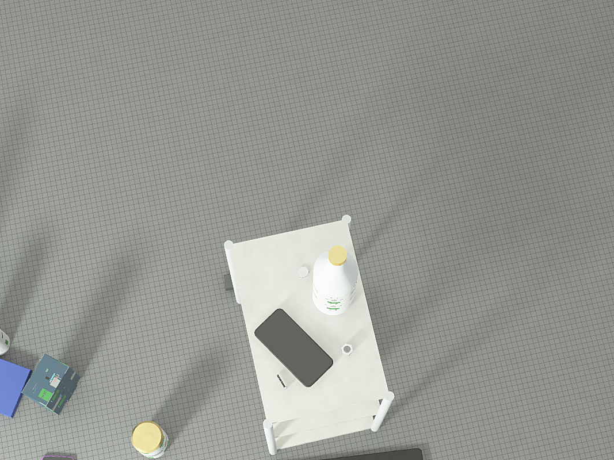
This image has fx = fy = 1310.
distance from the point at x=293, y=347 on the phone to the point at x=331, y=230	23 centimeters
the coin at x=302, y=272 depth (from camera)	241 centimeters
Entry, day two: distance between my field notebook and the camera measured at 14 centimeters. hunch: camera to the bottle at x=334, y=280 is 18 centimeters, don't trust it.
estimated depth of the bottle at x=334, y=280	218 centimeters
